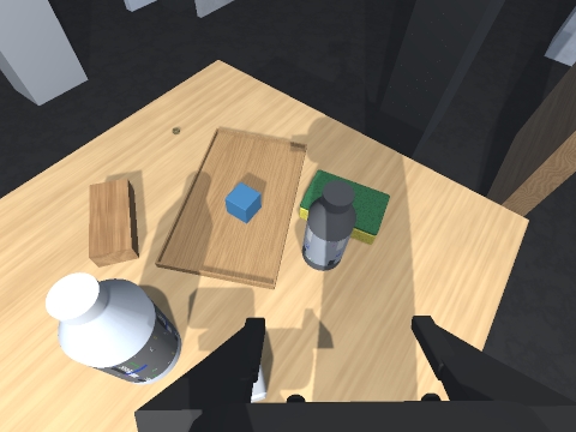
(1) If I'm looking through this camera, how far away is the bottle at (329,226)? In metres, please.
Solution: around 0.326 metres
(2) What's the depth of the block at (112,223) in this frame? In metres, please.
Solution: around 0.395 metres
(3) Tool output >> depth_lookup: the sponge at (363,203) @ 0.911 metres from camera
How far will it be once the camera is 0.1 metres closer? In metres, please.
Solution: 0.811 metres
